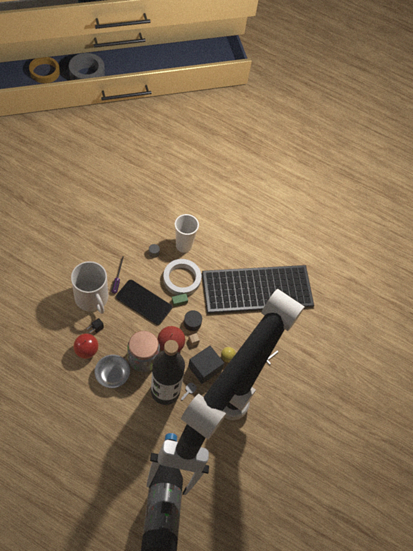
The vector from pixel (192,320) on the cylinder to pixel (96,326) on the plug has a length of 0.25 m.
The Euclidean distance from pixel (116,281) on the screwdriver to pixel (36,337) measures 0.26 m.
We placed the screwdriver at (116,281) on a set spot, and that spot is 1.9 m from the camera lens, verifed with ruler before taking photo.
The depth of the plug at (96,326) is 1.81 m.
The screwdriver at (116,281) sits 1.9 m from the camera.
